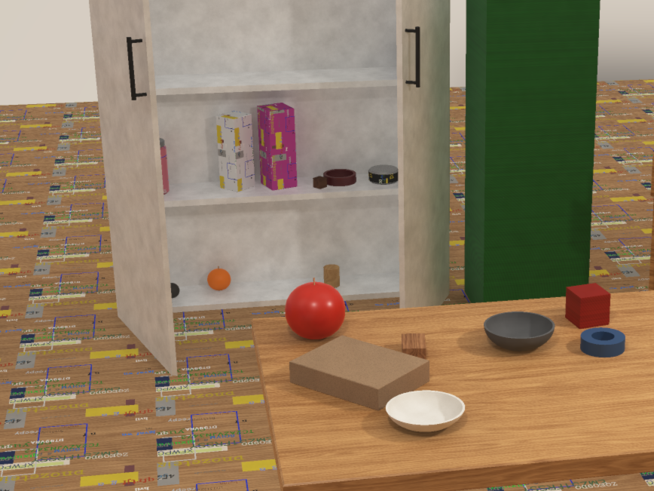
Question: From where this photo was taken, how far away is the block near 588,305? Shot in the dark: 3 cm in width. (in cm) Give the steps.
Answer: Actual size ~ 6.3 cm
Opposite edges: (566, 306), (609, 306)
Size in pixels = 609 - 566 = 43 px
Focal length ~ 1450 px
Distance from the camera = focal length * actual size / size in pixels = 1450 * 6.3 / 43 = 212.4 cm
